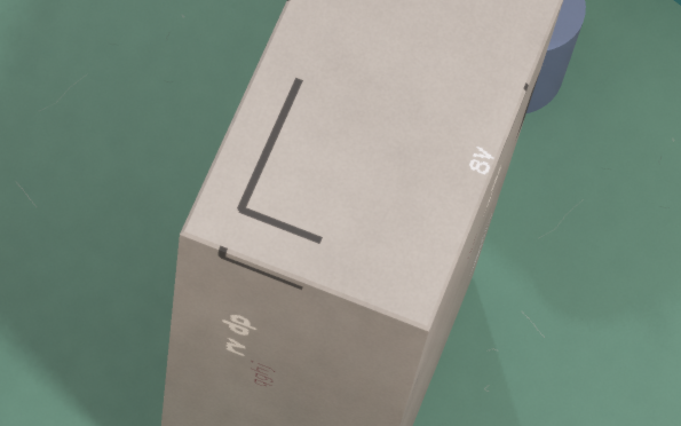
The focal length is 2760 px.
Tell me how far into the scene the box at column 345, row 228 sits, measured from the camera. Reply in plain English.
The box at column 345, row 228 sits about 62.8 cm away.
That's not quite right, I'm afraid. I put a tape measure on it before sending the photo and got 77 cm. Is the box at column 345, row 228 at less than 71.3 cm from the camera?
No.
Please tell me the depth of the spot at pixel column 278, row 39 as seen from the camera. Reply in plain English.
Depth: 79.5 cm.
